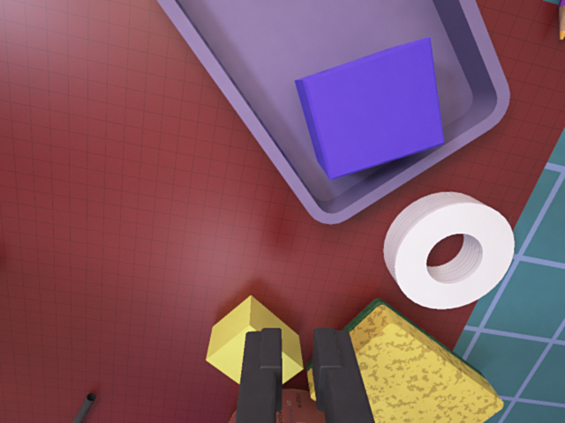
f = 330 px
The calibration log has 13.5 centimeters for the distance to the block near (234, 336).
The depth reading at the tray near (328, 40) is 11.3 centimeters.
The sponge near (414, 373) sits 14.7 centimeters from the camera.
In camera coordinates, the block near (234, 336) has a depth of 13.5 centimeters.
